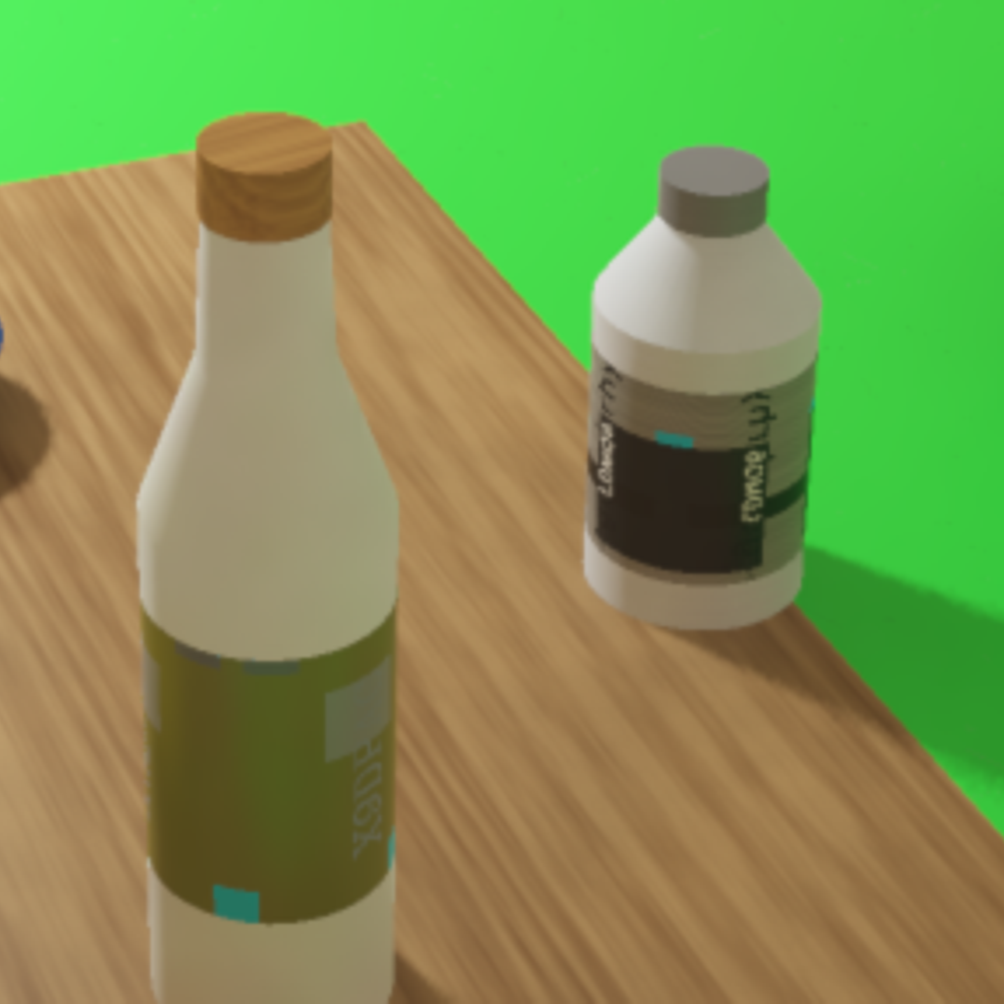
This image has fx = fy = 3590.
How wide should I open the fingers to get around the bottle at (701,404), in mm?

Just about 60 millimetres.

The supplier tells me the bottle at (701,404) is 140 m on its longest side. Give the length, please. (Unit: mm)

Roughly 138 millimetres. The 140 m figure must have the wrong number or unit.

